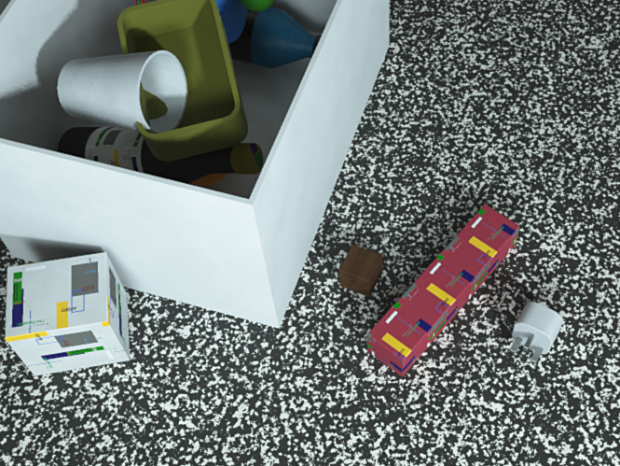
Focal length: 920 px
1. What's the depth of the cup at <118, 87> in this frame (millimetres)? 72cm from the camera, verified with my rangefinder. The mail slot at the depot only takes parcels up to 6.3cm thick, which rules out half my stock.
720
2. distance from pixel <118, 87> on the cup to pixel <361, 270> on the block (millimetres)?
247
